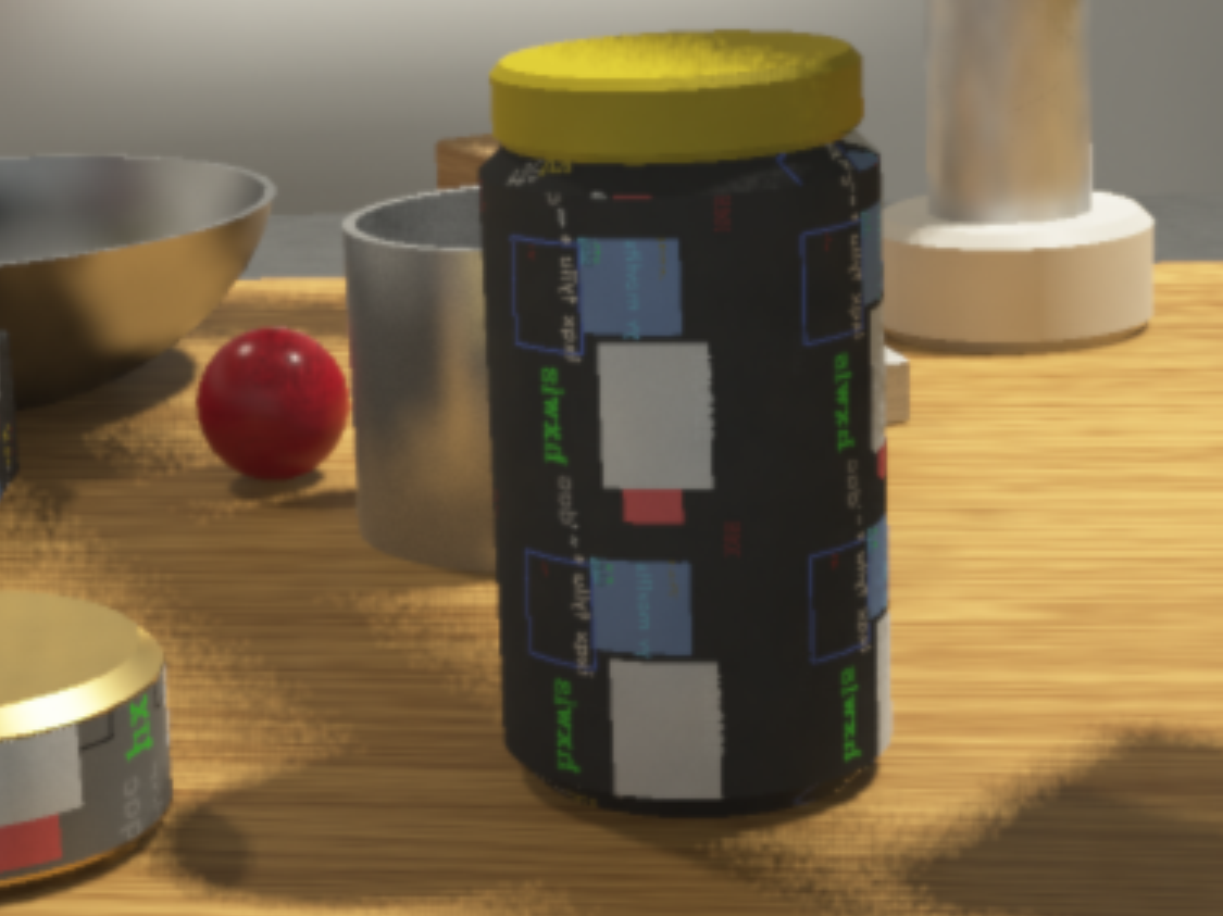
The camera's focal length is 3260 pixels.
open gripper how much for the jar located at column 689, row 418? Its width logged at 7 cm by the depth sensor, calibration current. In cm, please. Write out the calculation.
Physical span ~ 7.0 cm, as given
Answer: 7.0 cm
